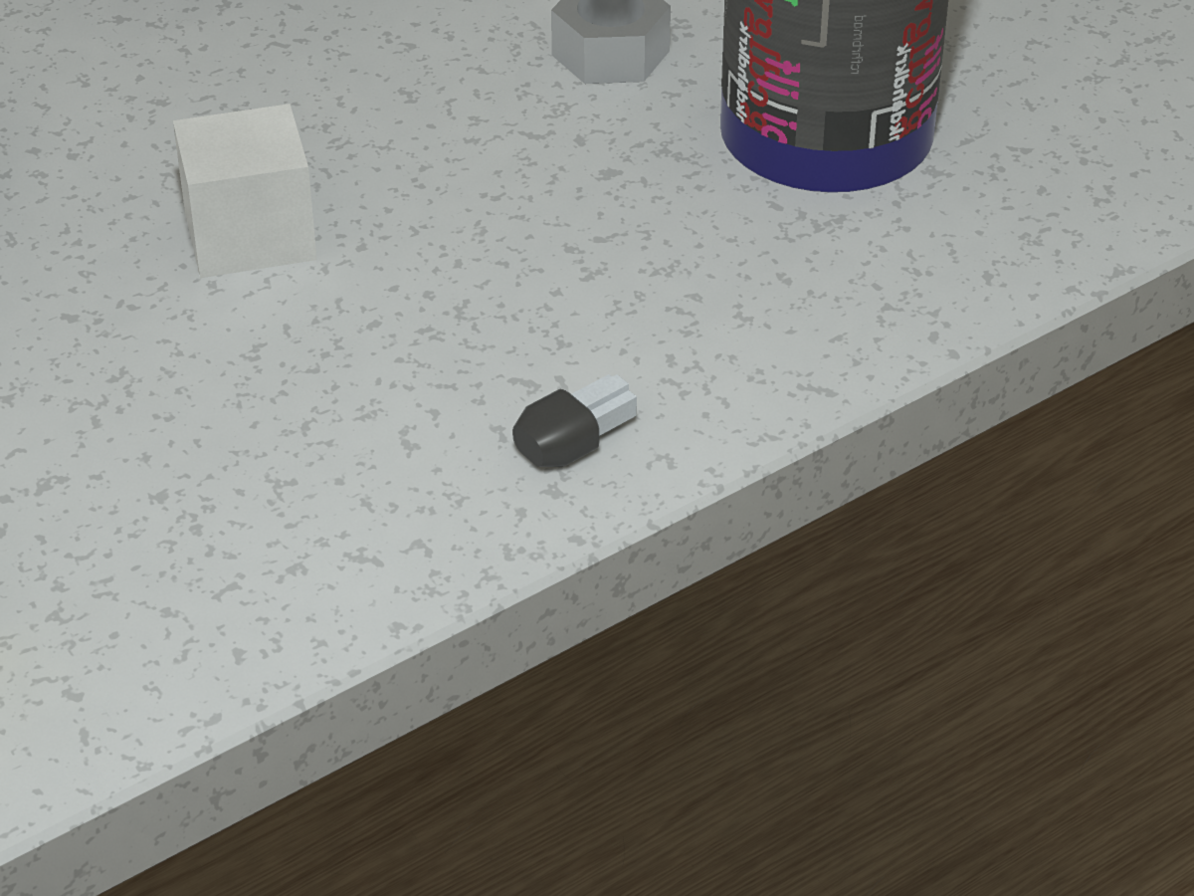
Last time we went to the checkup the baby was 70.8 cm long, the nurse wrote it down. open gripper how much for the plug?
1.8 cm
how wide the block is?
3.5 cm
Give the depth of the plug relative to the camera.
68 cm
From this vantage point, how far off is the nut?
80.4 cm
